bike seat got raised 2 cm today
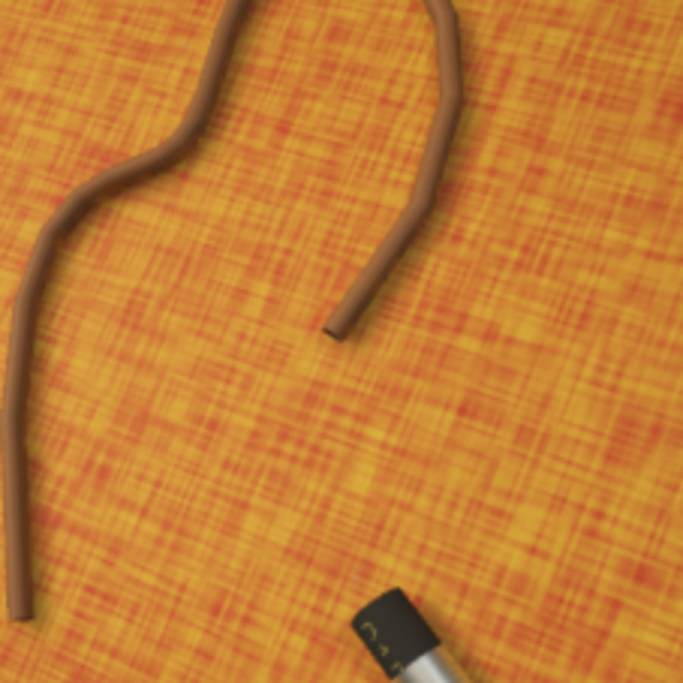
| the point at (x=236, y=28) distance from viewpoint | 19.1 cm |
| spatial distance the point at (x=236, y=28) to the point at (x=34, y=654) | 12.9 cm |
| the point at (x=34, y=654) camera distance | 15.4 cm |
